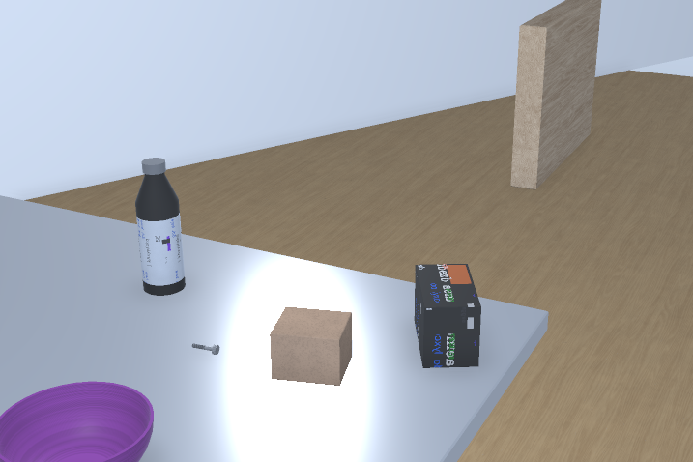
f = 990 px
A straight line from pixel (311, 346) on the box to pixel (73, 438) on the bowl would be 26.5 cm long.
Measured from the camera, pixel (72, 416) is 101.7 cm away.
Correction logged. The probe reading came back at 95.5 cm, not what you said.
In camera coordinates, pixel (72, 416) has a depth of 95.5 cm.
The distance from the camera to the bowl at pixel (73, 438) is 94.9 cm.
